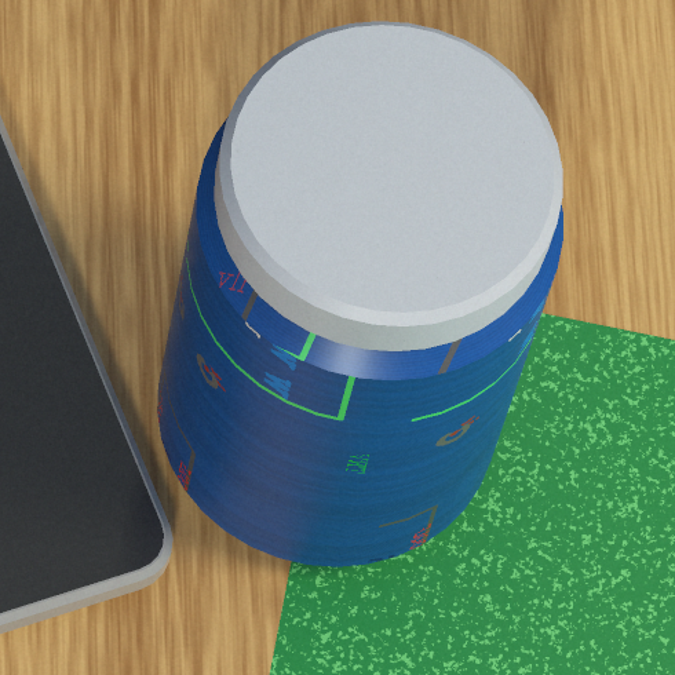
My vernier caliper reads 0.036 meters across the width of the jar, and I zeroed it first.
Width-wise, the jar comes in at 0.036 meters.
